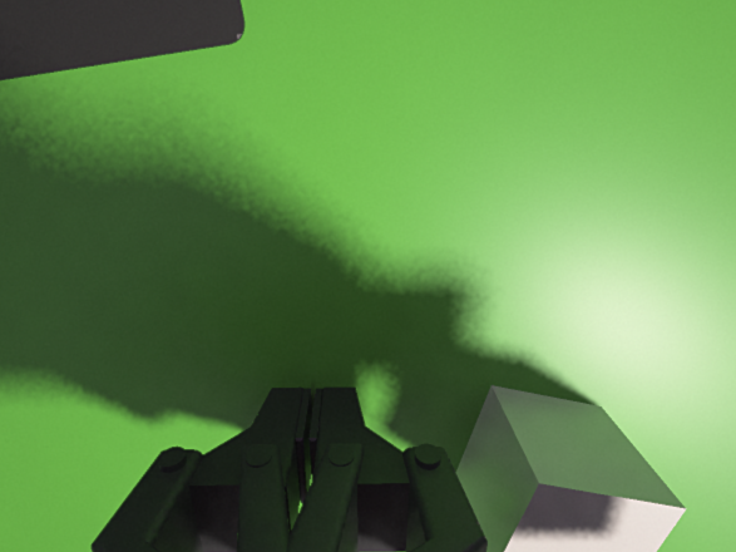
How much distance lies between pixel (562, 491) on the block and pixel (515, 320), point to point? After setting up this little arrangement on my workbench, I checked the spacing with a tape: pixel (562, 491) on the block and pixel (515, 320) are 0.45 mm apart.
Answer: I think there's been a mix-up: it looks like 33 mm, not 0.45 mm.
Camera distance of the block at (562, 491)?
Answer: 71 mm
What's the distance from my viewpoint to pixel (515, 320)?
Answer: 90 mm
